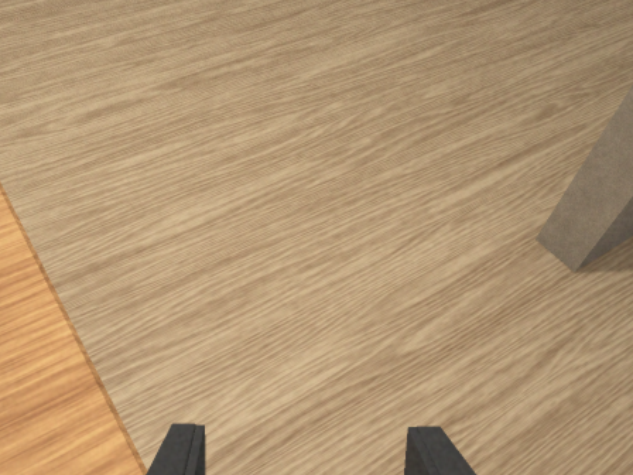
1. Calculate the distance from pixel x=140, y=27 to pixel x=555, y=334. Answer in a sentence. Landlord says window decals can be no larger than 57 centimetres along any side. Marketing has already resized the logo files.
Between pixel x=140, y=27 and pixel x=555, y=334, the distance is 137.9 centimetres.
